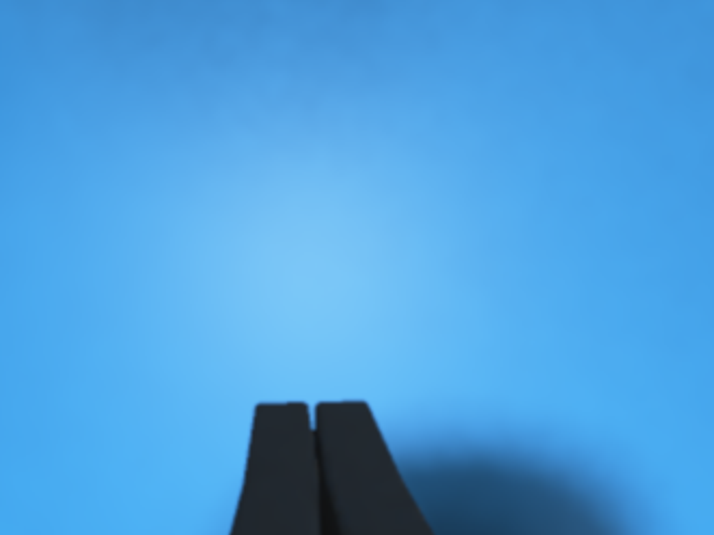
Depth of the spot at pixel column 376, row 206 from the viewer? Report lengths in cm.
The depth is 21.3 cm.

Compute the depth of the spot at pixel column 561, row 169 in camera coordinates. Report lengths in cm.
The depth is 21.8 cm.

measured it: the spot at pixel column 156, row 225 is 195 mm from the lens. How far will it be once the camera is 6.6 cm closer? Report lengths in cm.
That would be 12.9 cm.

